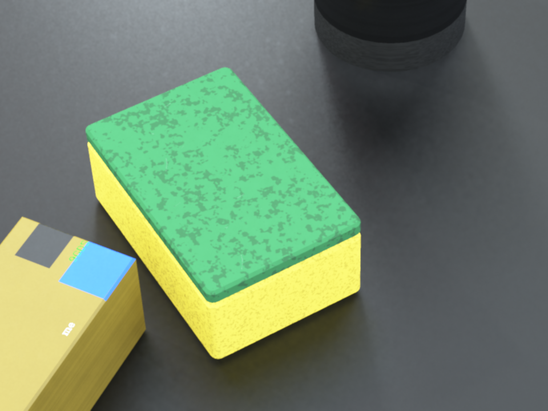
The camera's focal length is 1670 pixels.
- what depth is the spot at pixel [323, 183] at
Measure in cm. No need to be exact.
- 56 centimetres
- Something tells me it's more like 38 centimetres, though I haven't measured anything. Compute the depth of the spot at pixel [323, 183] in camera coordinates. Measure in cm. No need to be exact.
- 56 centimetres
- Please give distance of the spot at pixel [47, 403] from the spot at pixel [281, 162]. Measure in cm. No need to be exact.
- 12 centimetres
